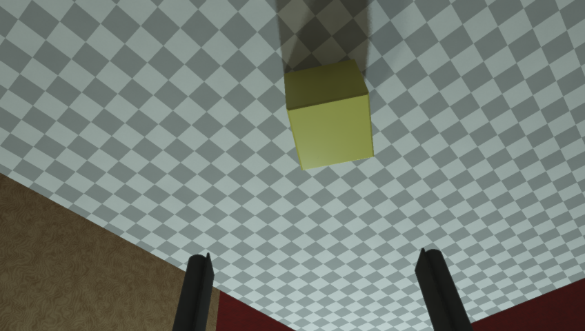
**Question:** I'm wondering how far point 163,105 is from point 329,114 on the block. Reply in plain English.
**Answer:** roughly 0.104 metres

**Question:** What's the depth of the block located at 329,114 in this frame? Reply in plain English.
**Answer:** The depth is 0.189 metres.

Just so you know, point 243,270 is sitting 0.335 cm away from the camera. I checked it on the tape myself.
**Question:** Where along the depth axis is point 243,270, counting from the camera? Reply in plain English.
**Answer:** About 0.335 metres, going by the photo. Is 0.335 cm a typo?

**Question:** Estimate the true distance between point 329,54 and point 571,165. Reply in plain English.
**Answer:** My estimate is 0.204 metres.

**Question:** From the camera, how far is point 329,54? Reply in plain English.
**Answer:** Its depth is about 0.213 metres.

